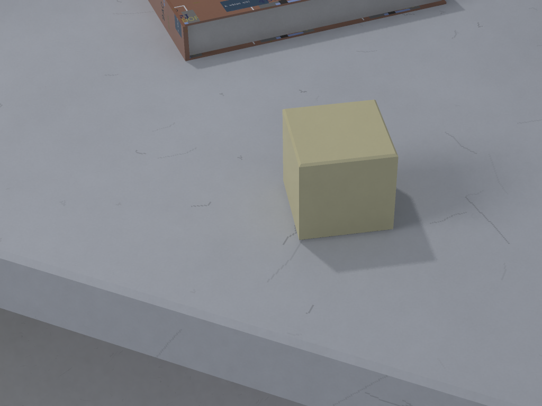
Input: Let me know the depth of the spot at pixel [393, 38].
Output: Roughly 0.491 m from the viewpoint.
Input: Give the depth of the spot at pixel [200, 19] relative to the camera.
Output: 0.472 m from the camera.
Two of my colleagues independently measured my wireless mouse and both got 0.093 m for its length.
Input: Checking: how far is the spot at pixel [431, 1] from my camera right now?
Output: It's about 0.512 m away.
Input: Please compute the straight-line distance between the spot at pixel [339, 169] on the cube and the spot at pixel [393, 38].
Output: Roughly 0.136 m in a straight line.
